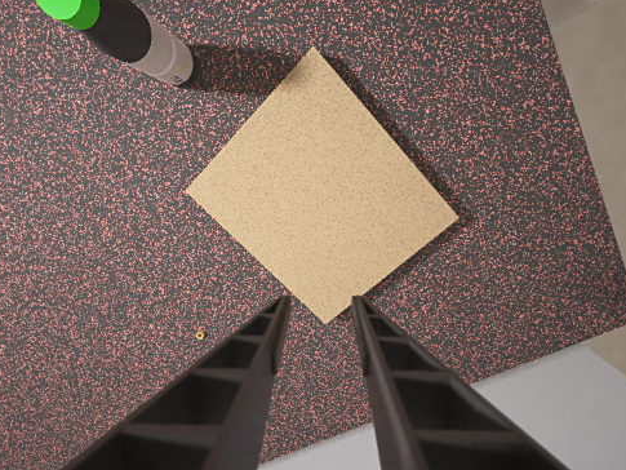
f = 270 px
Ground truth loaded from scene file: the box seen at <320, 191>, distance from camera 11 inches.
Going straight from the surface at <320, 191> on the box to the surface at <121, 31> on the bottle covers 8 inches.
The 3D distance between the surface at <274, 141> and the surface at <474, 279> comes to 11 inches.
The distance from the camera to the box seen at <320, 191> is 11 inches.
